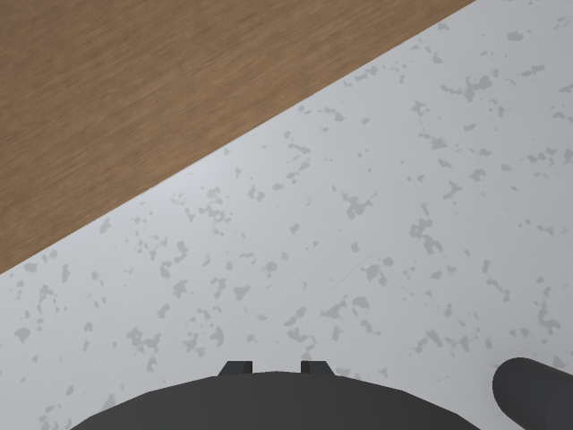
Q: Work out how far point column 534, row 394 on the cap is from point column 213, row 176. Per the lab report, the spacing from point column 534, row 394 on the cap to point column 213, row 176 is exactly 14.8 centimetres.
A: 14.8 centimetres
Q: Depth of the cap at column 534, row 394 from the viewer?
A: 9.6 centimetres.
